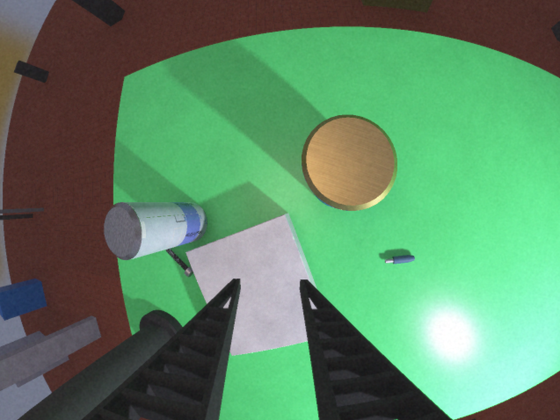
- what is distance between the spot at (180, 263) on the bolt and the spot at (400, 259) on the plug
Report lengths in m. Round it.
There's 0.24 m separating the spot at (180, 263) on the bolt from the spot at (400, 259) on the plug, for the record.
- As the crow flies, the spot at (180, 263) on the bolt to the spot at (400, 259) on the plug is 0.24 m.
